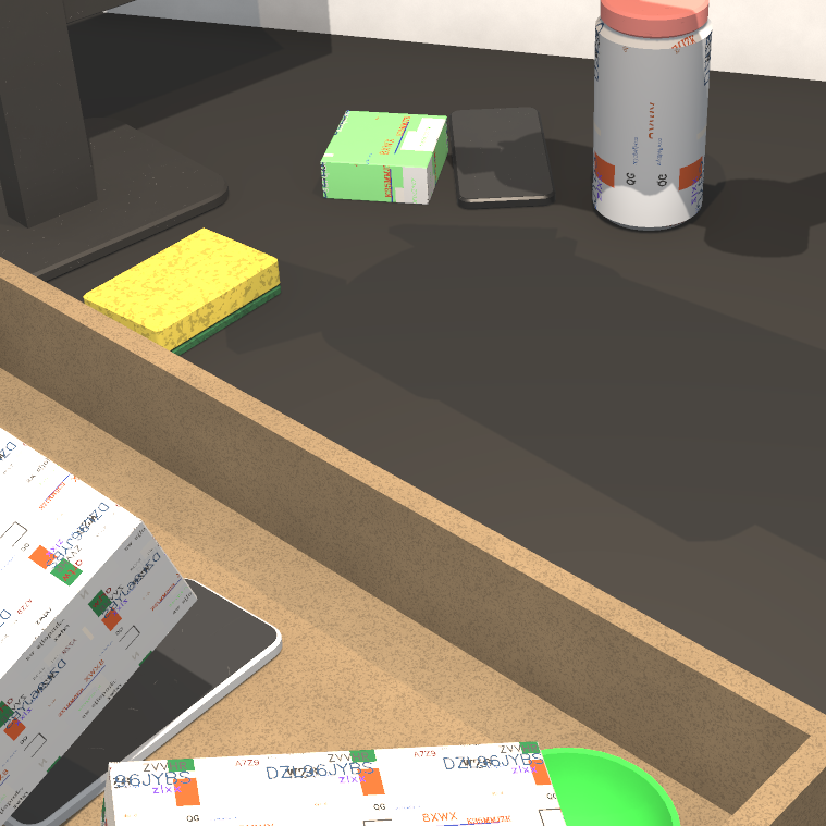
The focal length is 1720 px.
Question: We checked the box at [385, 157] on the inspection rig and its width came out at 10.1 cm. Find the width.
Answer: 10.1 cm.

